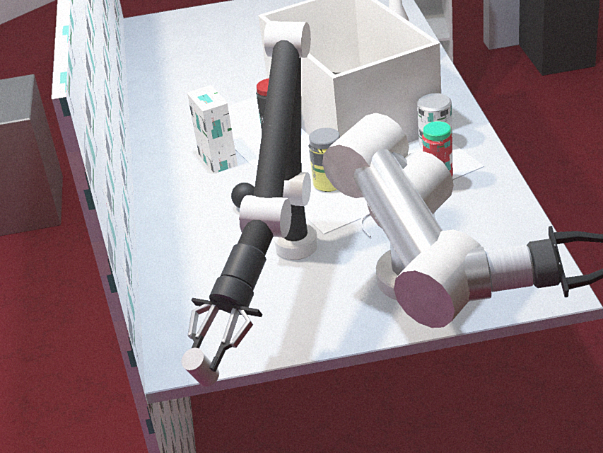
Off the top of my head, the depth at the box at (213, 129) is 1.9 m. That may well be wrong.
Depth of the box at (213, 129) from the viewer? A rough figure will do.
2.3 m
